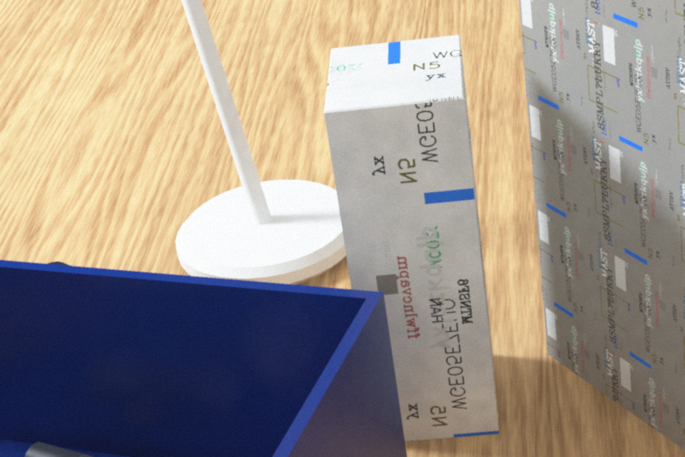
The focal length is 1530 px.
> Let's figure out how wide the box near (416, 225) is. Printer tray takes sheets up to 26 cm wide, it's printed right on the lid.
6.6 cm
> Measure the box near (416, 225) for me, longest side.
20.8 cm
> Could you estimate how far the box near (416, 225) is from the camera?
74.2 cm
